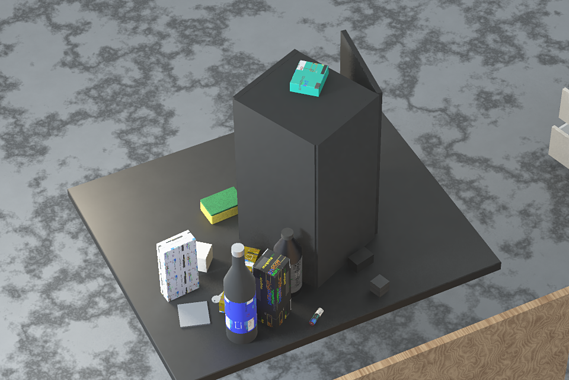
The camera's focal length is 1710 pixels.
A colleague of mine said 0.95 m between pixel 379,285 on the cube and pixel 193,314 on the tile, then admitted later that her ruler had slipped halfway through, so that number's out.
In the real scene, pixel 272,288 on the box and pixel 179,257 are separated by 0.25 m, point to point.
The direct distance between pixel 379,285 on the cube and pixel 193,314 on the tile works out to 0.46 m.
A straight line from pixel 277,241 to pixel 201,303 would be 0.24 m long.
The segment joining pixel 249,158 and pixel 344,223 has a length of 0.29 m.
